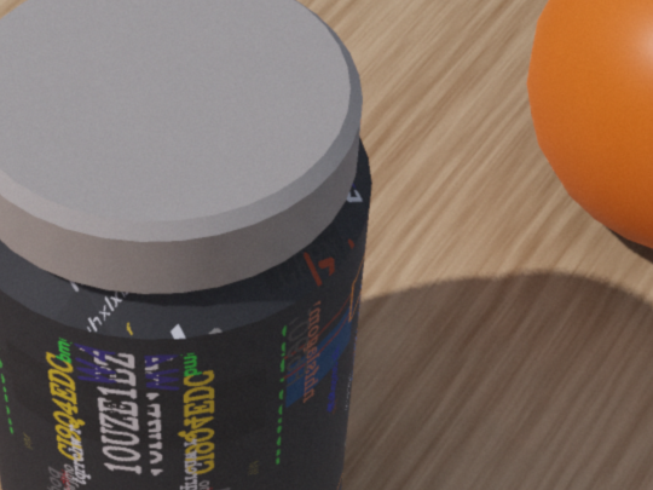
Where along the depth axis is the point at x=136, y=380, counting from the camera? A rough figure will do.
0.23 m
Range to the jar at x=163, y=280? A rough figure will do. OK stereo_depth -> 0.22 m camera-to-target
0.22 m
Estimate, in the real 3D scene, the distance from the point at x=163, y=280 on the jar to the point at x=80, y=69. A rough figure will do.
0.04 m
